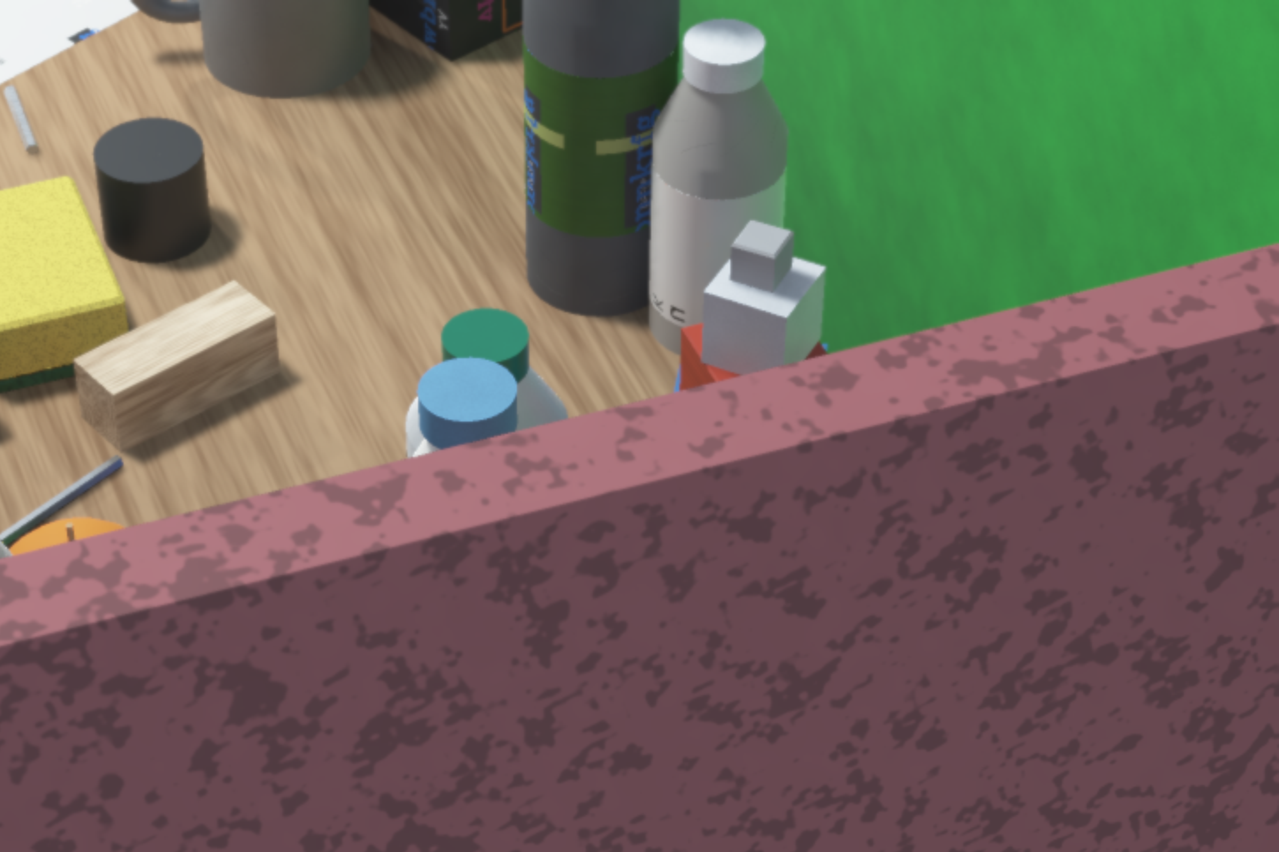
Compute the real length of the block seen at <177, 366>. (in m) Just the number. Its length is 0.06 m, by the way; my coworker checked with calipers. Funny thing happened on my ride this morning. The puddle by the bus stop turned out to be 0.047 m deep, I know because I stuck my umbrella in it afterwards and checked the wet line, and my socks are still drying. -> 0.06
